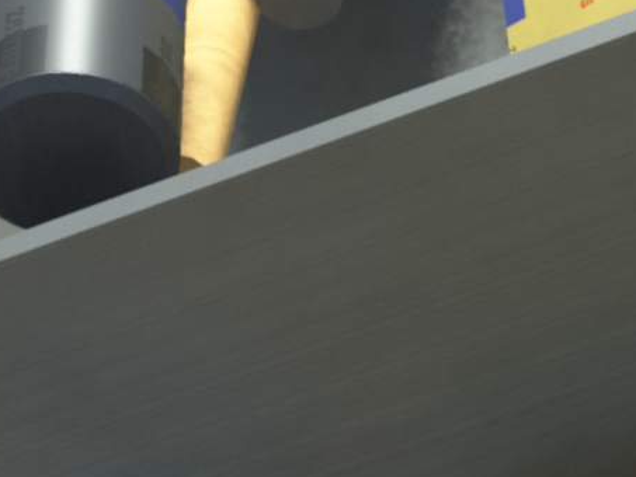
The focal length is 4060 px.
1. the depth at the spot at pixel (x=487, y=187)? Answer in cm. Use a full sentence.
The spot at pixel (x=487, y=187) is at a depth of 116 cm.
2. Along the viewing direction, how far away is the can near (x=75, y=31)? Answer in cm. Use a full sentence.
The can near (x=75, y=31) sits 121 cm from the camera.
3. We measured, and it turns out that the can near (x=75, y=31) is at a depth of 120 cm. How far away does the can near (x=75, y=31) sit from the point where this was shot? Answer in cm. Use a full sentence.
The camera sees the can near (x=75, y=31) at a depth of 120 cm.
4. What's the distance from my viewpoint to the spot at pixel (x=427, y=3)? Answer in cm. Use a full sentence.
Measured from the camera, the spot at pixel (x=427, y=3) is 147 cm away.
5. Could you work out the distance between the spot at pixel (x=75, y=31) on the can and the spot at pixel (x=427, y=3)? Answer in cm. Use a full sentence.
The vector from the spot at pixel (x=75, y=31) on the can to the spot at pixel (x=427, y=3) has a length of 29 cm.
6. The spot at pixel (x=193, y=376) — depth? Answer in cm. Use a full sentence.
The distance between the lens and the spot at pixel (x=193, y=376) is 121 cm.
